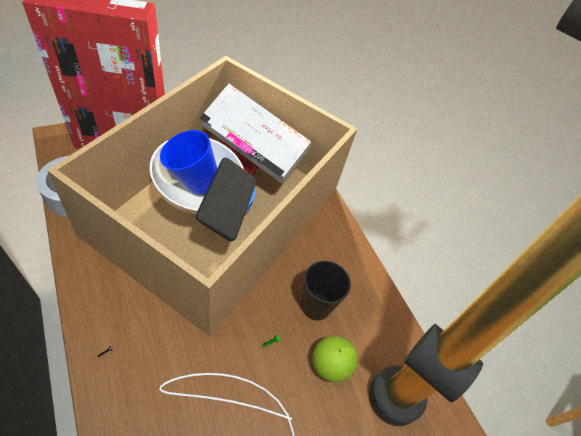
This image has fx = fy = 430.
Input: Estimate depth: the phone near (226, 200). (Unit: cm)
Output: 67.5 cm.
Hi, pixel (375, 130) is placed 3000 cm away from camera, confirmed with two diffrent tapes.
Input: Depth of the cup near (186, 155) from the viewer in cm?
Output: 73.8 cm.
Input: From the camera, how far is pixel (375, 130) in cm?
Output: That 3000 cm doesn't fit this picture. I'd estimate 210.4 cm.
